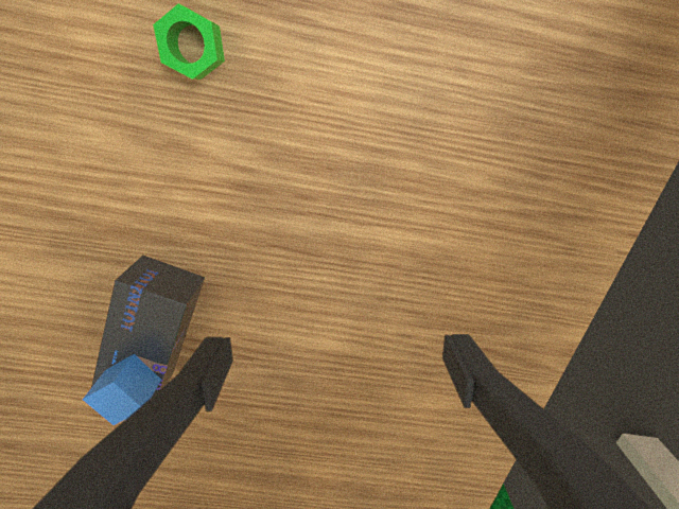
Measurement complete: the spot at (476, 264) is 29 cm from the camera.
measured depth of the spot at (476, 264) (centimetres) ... 29
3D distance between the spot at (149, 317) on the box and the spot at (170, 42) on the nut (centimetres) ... 17.2
